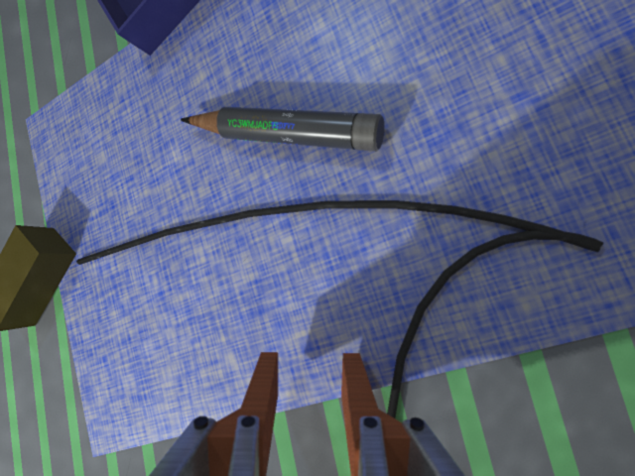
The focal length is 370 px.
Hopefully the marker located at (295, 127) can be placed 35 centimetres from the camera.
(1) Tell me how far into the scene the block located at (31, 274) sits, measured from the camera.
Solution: Roughly 22.3 centimetres.
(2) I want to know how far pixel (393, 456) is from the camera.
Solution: The depth is 11.6 centimetres.
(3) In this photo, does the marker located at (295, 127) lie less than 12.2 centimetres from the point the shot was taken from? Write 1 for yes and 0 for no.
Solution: 0
